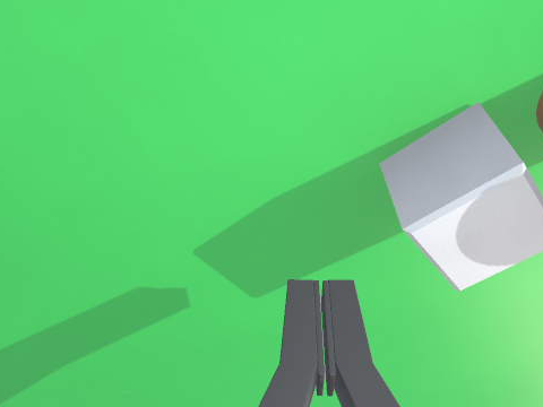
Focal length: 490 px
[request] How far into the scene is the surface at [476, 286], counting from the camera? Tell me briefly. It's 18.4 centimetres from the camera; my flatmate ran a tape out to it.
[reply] The camera is 18.4 centimetres from the surface at [476, 286].
